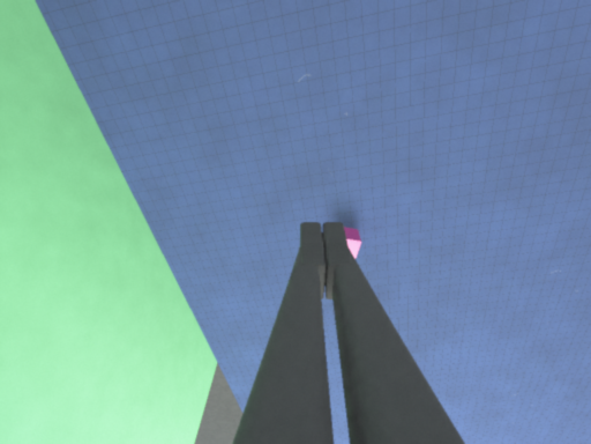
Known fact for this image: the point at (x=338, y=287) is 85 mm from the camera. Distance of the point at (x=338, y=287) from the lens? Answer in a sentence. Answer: No need to estimate: it's 85 mm.
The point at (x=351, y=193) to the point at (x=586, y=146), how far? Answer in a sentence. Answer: It comes to 199 mm.
